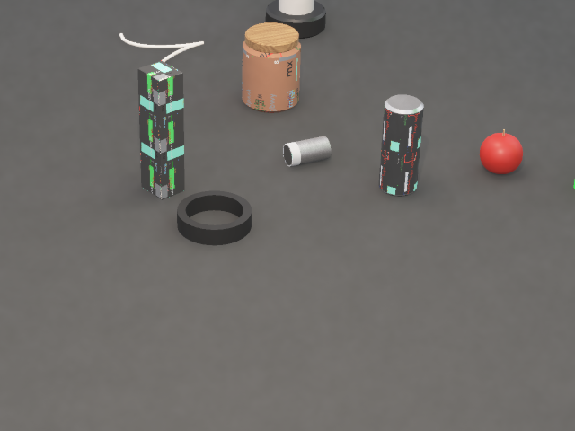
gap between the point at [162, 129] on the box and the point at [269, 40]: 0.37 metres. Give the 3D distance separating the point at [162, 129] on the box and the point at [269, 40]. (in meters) 0.37 metres
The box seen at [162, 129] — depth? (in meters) Approx. 2.3 metres
